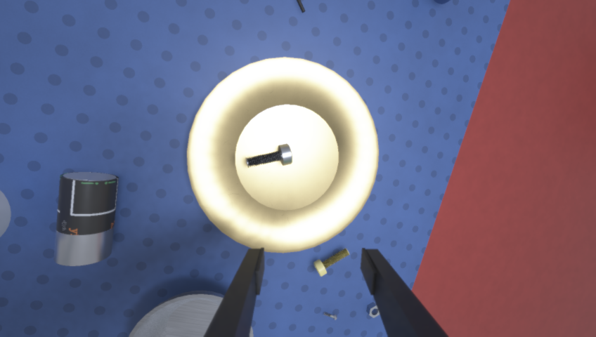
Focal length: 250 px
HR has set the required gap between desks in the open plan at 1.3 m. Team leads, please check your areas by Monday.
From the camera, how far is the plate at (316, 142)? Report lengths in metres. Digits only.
0.237
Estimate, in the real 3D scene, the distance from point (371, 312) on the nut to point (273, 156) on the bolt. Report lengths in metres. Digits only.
0.207
